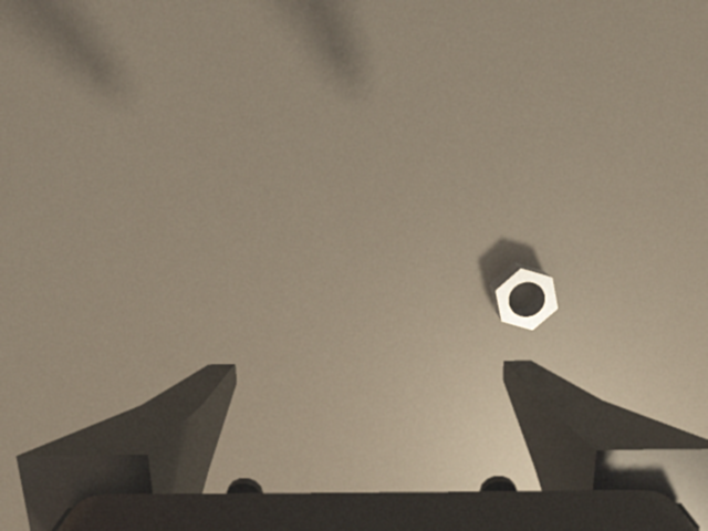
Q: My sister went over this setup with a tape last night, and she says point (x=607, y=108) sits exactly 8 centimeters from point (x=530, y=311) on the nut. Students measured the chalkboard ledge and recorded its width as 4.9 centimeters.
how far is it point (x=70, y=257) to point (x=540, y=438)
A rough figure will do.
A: approximately 19 centimeters
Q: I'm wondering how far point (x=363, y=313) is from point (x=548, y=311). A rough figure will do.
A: approximately 7 centimeters
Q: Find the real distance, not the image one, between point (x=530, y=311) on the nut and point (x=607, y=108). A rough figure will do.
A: 8 centimeters
